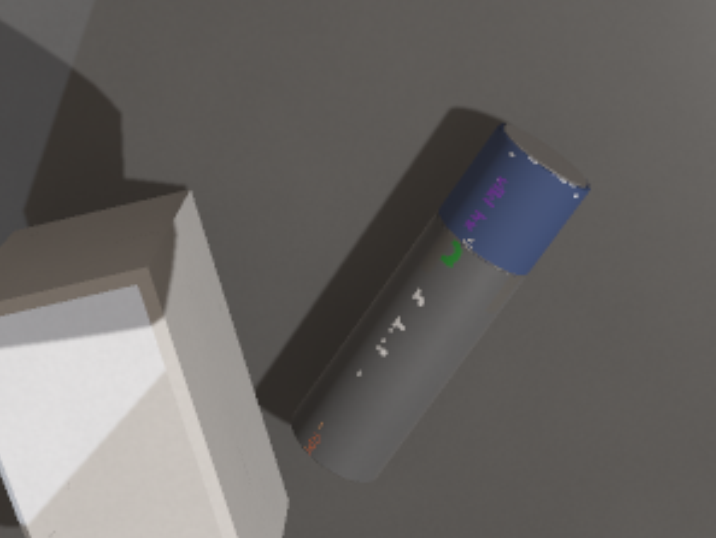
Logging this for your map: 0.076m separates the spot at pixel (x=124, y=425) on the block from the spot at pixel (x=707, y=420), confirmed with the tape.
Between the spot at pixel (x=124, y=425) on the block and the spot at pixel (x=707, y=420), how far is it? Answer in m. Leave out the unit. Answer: 0.076
